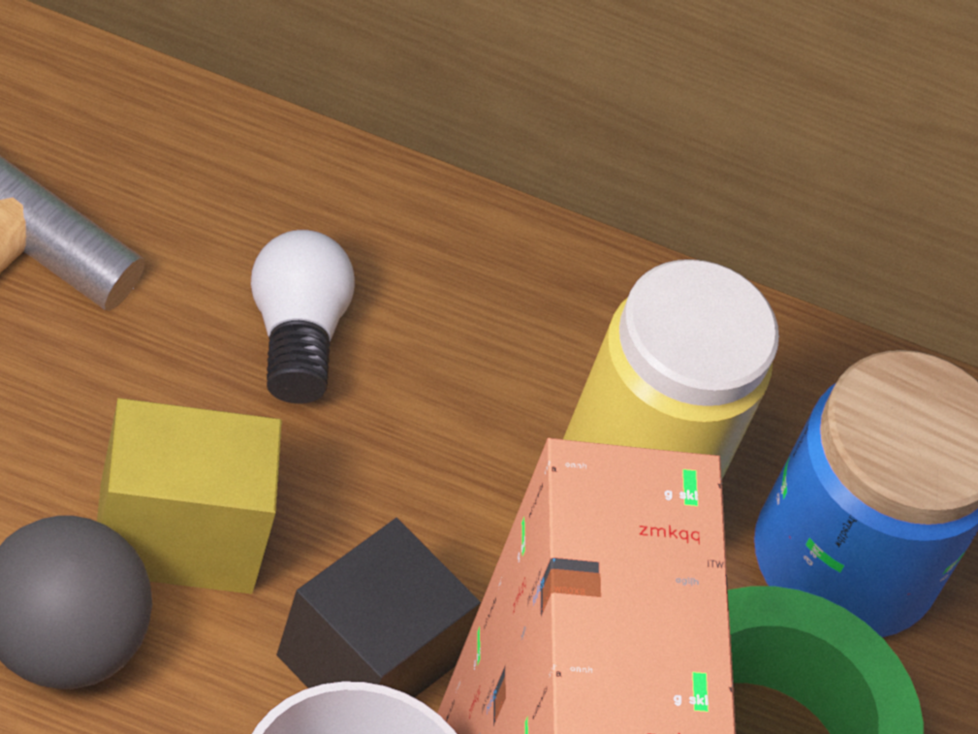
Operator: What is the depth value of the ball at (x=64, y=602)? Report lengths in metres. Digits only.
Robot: 1.26
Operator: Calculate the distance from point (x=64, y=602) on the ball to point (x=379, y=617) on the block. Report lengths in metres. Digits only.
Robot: 0.12
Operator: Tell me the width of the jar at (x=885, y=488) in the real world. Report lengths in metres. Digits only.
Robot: 0.08
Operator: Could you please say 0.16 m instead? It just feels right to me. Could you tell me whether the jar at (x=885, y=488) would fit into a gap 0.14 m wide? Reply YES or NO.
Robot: YES.
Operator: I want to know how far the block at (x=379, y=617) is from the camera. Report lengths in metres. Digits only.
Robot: 1.29
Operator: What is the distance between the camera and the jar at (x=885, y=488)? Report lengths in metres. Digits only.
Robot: 1.3
